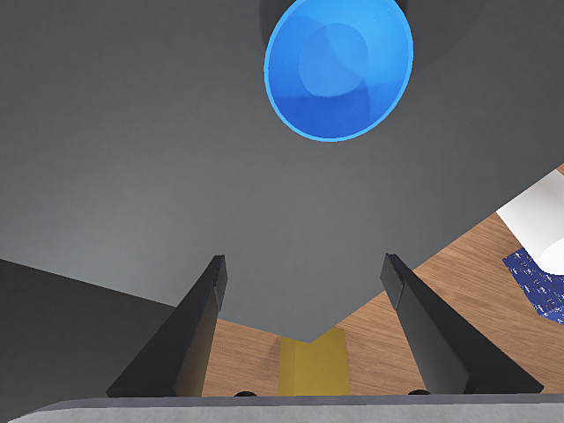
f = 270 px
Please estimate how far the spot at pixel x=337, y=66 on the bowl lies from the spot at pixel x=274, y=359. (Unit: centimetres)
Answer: 249
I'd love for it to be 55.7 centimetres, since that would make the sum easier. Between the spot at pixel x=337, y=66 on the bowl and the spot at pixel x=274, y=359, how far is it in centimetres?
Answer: 249
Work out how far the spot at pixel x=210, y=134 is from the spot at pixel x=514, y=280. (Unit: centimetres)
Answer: 169.2
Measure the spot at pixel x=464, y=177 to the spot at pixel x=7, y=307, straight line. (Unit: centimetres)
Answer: 142.6
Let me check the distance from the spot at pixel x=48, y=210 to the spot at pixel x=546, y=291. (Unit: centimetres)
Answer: 154.7
